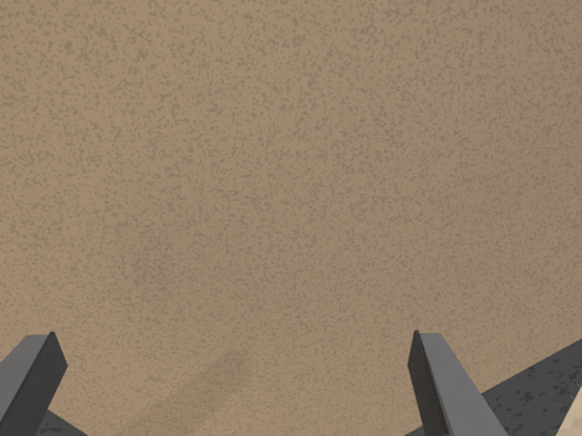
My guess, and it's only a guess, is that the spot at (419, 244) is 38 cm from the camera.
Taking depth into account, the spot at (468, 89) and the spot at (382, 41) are 3.4 cm apart.
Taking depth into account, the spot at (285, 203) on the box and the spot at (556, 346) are 14.4 cm apart.
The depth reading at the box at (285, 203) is 16.6 cm.
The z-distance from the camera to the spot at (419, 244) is 18 cm.
